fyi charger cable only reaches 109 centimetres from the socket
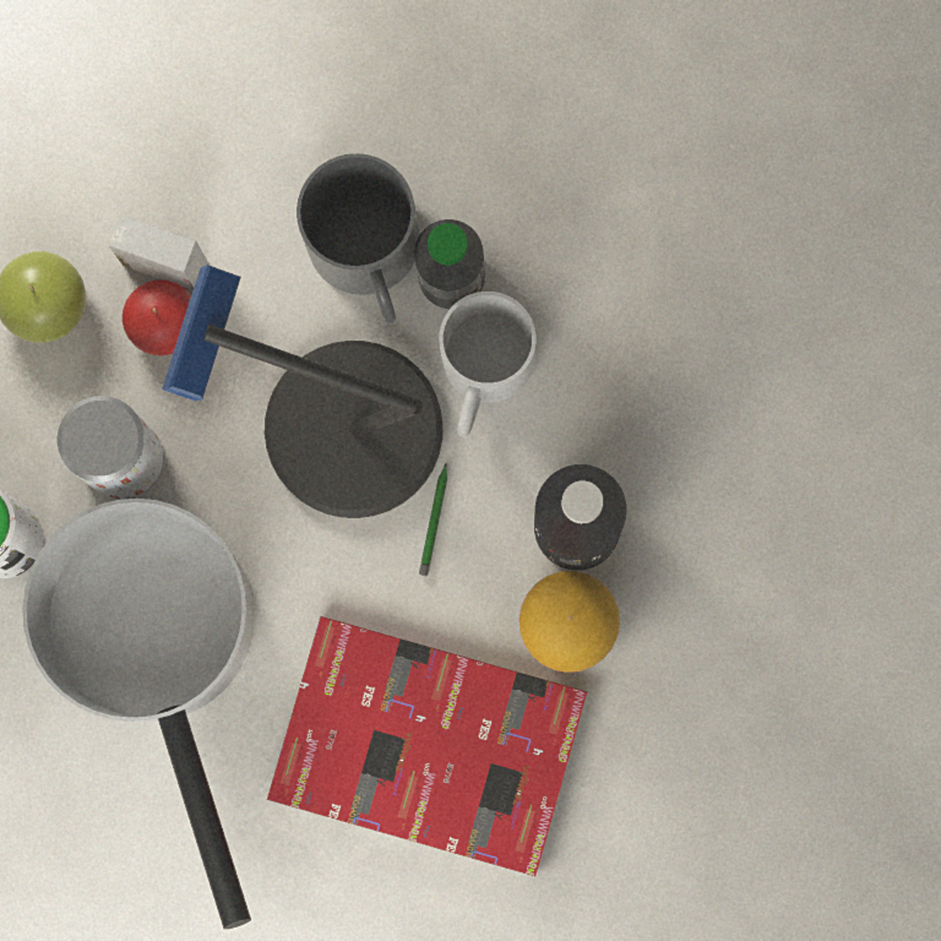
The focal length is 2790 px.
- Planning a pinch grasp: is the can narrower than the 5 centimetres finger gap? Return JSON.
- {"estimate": false}
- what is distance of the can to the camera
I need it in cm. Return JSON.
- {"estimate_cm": 211}
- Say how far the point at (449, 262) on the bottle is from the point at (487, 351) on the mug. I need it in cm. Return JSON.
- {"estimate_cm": 14}
